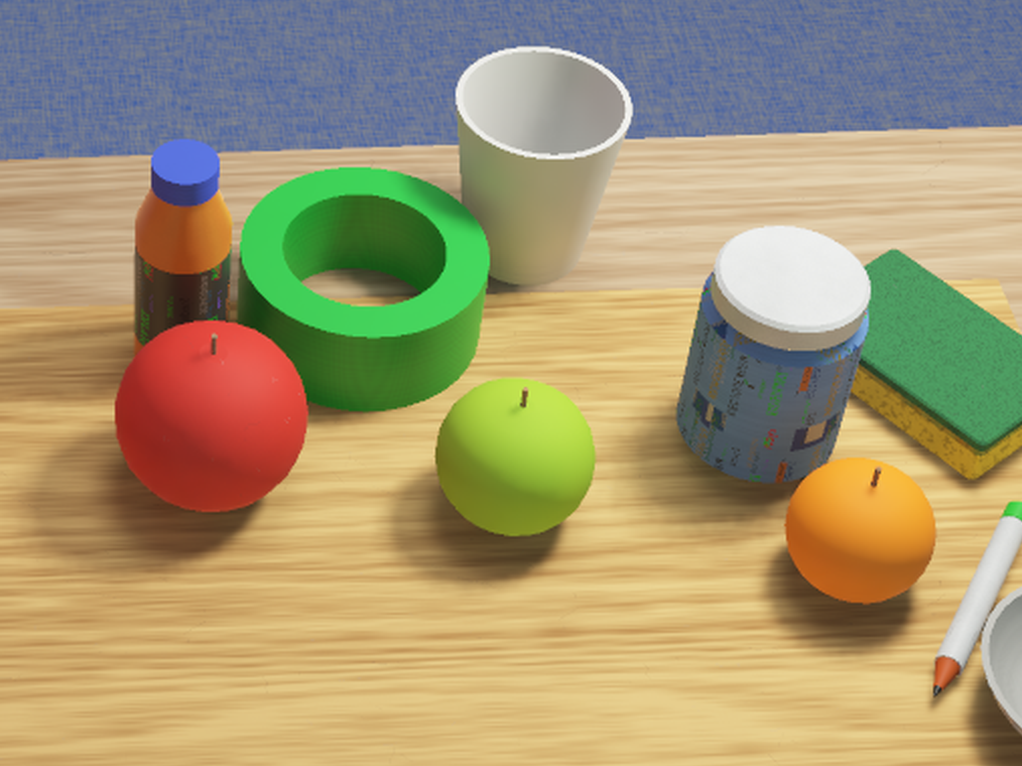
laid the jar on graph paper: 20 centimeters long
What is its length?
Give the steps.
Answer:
Physical size = 20.0 cm (from the question)
No estimate is needed, so the answer is 20.0 cm.
